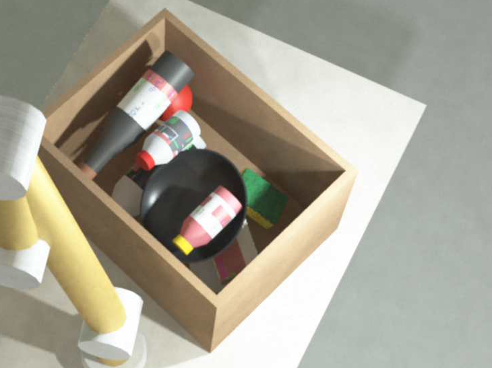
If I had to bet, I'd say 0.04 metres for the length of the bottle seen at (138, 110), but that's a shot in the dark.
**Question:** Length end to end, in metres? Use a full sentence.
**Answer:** The longest visible dimension of the bottle seen at (138, 110) is 0.23 metres.

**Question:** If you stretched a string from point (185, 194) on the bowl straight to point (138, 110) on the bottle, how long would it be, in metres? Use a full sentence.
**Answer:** A string stretched from point (185, 194) on the bowl to point (138, 110) on the bottle would measure 0.15 metres.

